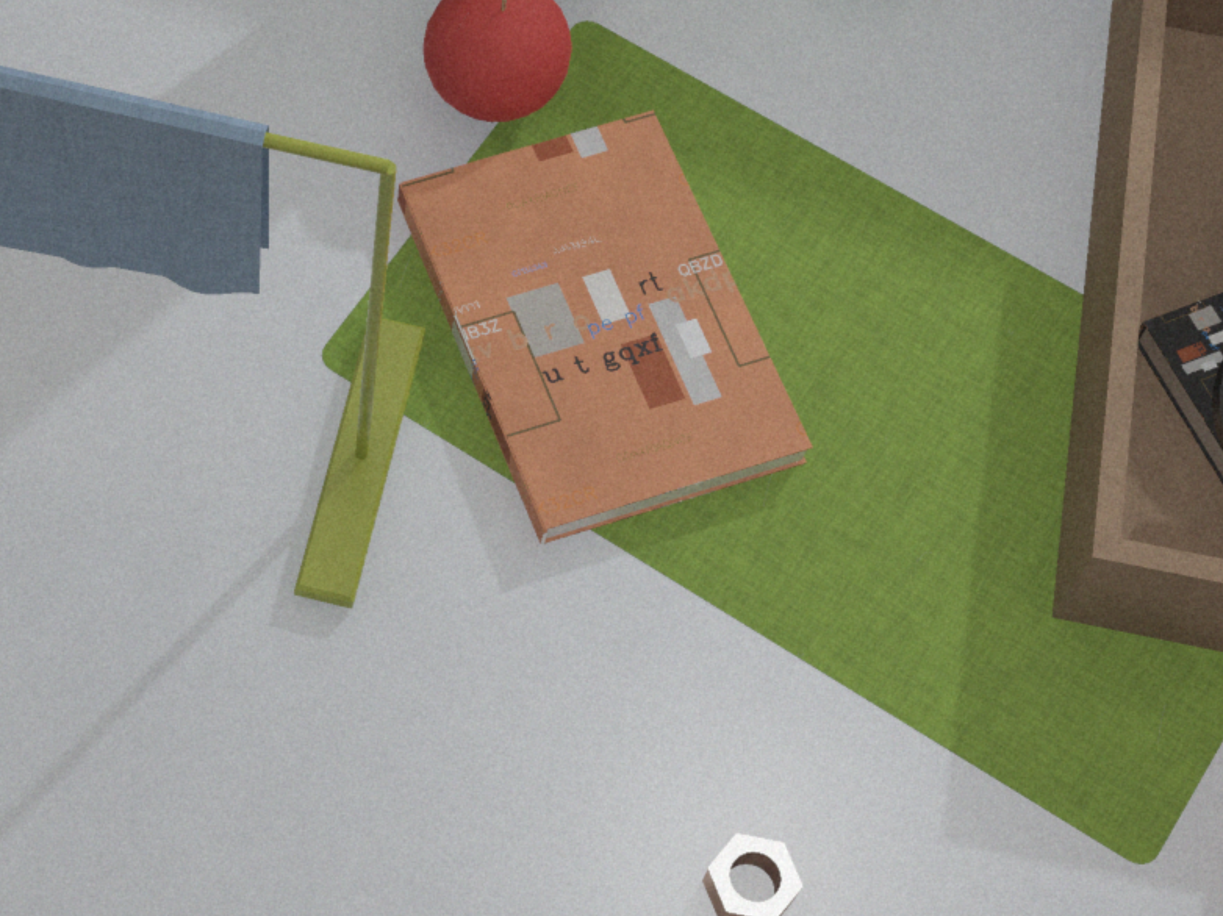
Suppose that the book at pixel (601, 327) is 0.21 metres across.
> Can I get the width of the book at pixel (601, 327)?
0.21 metres
